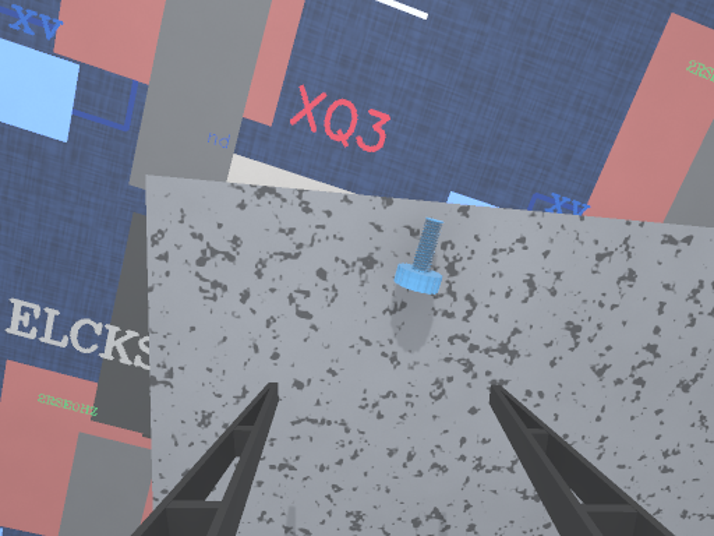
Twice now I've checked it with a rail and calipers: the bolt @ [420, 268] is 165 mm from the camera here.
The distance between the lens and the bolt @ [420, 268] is 165 mm.
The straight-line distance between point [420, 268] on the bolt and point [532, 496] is 140 mm.
